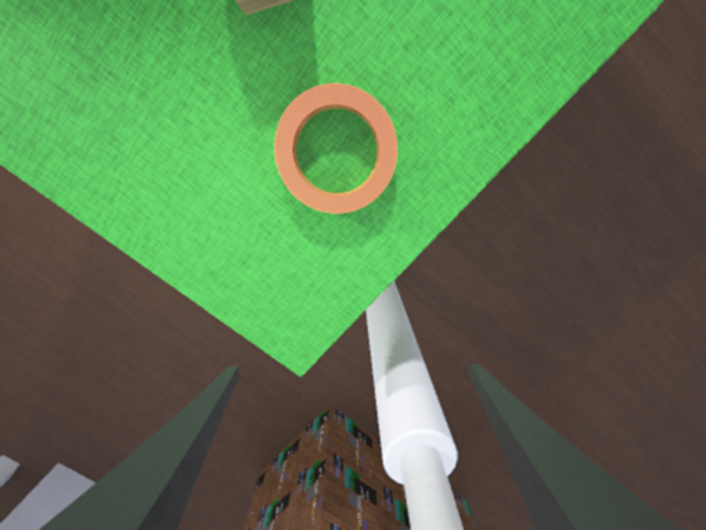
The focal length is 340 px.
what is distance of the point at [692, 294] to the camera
134 cm, roughly.
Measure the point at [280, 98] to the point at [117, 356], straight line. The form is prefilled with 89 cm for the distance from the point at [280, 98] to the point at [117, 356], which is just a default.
approx 152 cm
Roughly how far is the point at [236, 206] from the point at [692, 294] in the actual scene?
180 cm
